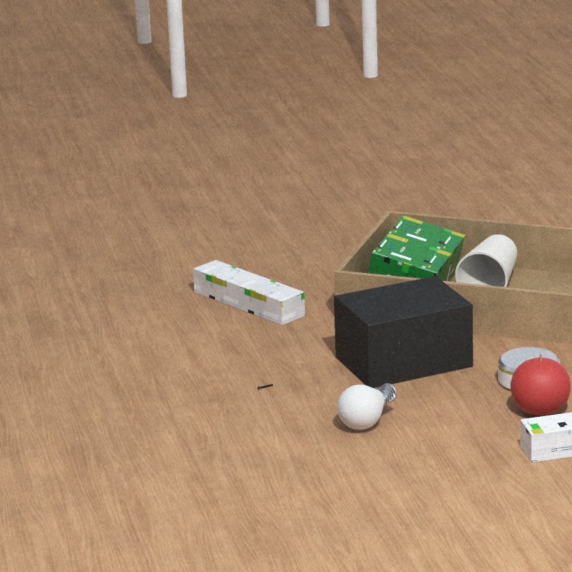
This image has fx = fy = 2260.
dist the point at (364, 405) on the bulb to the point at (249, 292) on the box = 1.5 feet
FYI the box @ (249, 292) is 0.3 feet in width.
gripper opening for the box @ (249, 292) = 0.3 feet
